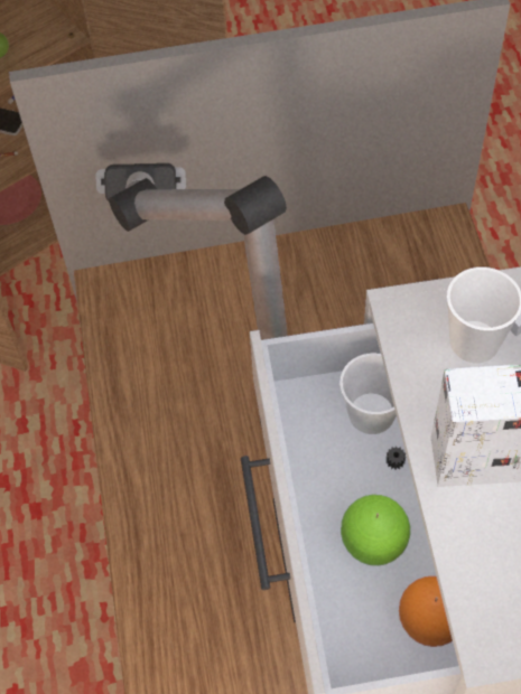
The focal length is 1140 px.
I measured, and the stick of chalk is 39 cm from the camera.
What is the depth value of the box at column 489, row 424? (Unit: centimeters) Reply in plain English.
It's about 117.2 cm away.

